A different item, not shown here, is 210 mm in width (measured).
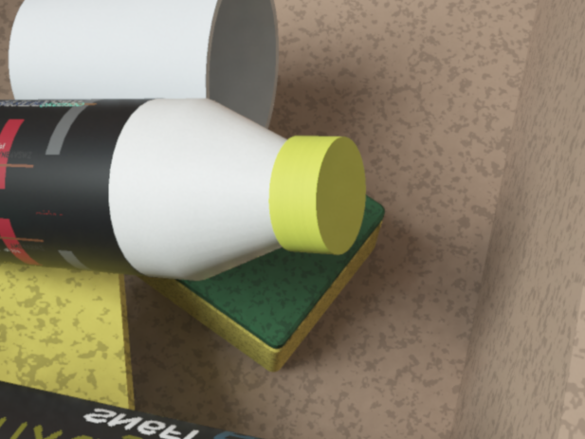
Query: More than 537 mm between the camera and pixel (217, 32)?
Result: No.
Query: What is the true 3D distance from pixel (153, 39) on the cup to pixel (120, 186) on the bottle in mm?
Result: It comes to 79 mm.
